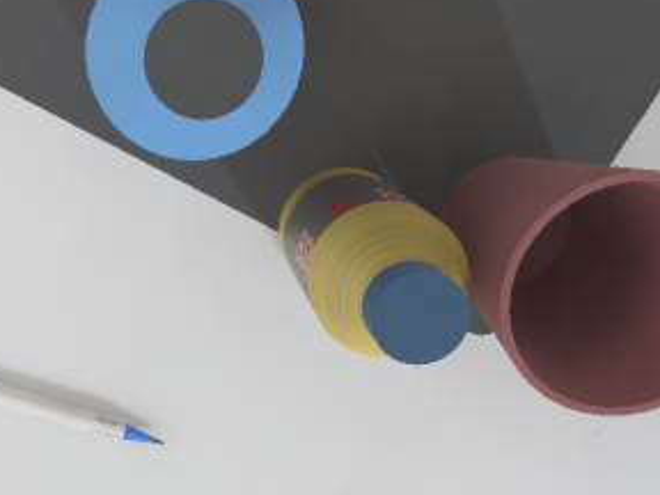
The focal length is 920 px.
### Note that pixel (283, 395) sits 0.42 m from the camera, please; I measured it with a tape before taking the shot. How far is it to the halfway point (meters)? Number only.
0.21

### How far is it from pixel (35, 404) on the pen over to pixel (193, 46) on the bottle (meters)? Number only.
0.22

